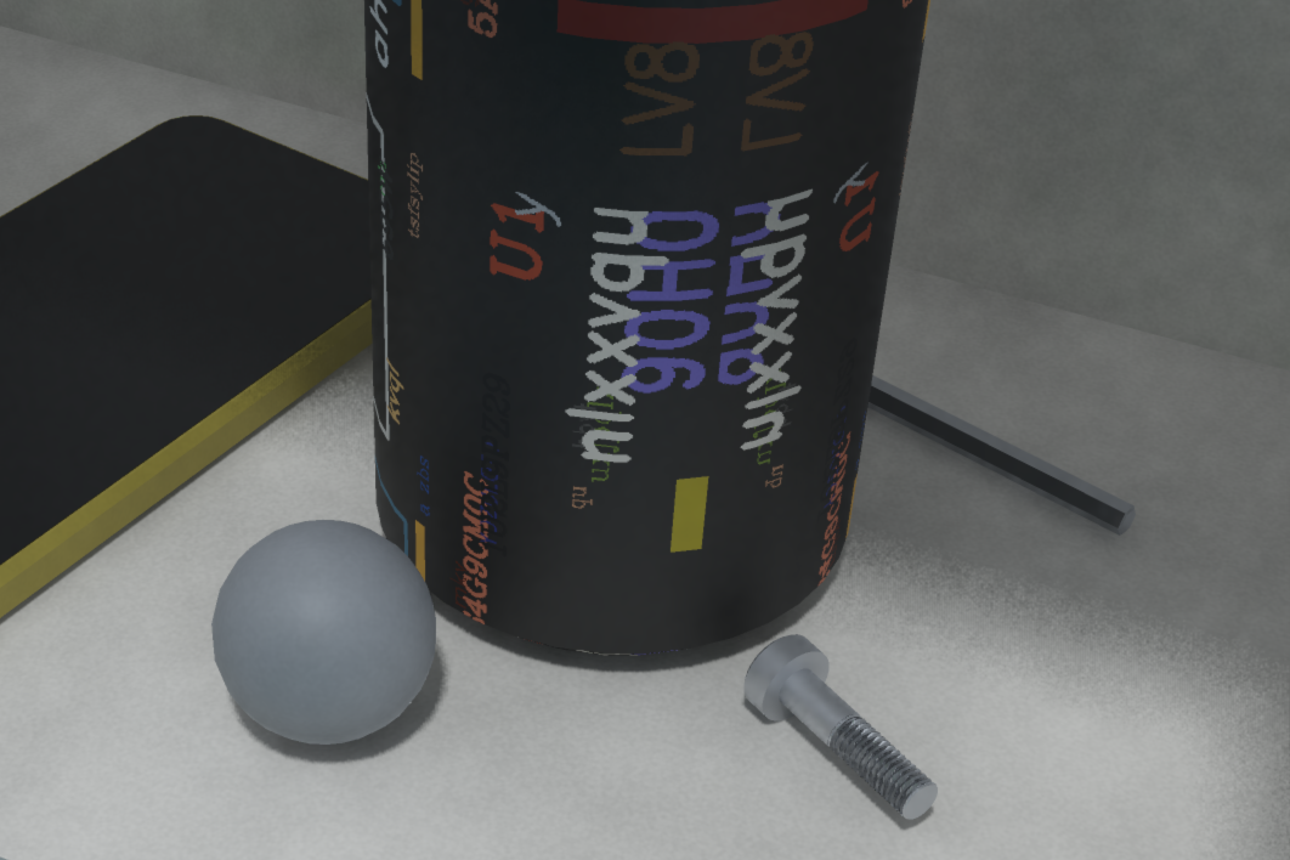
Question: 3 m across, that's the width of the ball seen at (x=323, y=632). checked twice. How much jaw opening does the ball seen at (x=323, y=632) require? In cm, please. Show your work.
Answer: 3 m can't be right, so I'll go by the picture.
Distance ≈ 28.3 cm
Opposite edges: (213, 632), (435, 632)
Size in the image = 435 - 213 = 222 px
Focal length ≈ 2230 px
True size = distance · size in the image / focal length = 28.3 · 222 / 2230 = 2.8 cm
